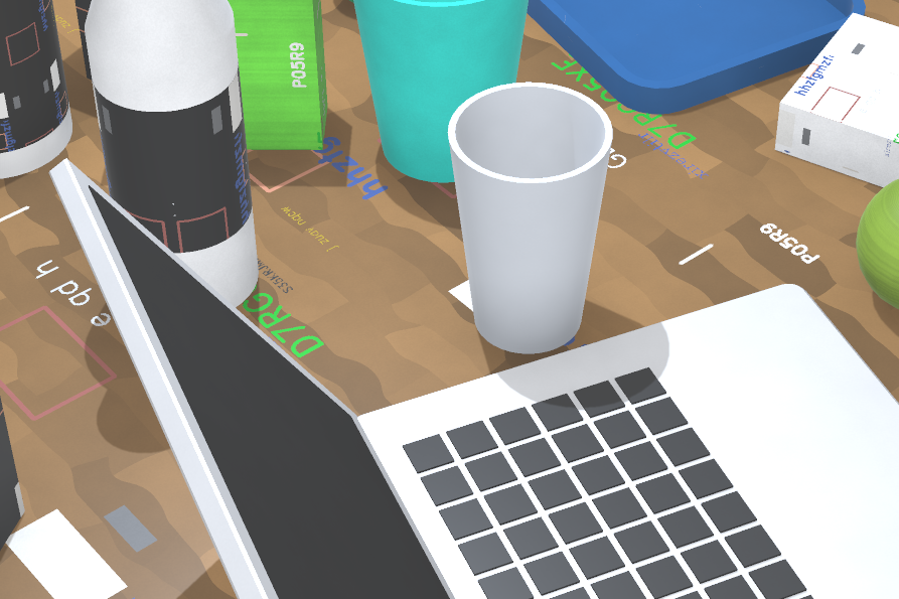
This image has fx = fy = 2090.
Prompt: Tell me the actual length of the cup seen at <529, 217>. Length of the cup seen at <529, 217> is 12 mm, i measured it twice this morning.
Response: About 11.6cm, going by the photo. Is 12 mm a typo?

